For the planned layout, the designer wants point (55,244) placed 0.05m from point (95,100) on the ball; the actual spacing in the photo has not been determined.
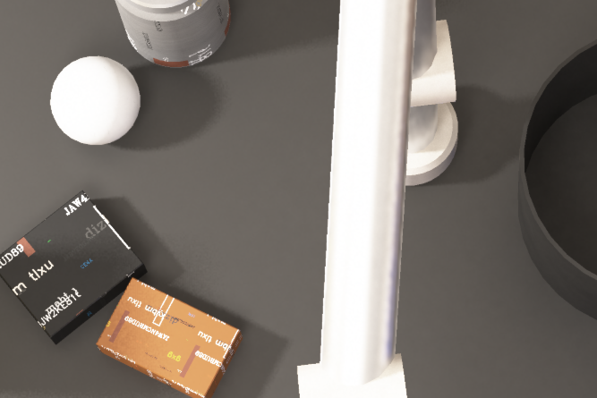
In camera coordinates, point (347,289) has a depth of 1.33m.
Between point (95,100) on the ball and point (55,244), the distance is 0.11m.
